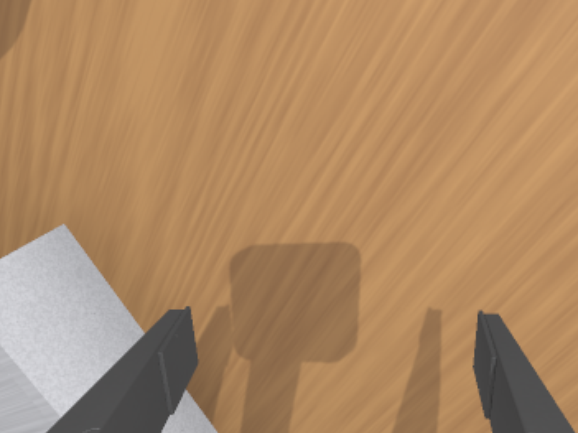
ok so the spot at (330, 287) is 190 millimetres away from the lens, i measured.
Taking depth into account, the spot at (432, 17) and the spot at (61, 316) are 160 millimetres apart.
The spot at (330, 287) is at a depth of 190 millimetres.
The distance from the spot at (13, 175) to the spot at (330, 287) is 125 millimetres.
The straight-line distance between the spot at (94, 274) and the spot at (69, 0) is 97 millimetres.
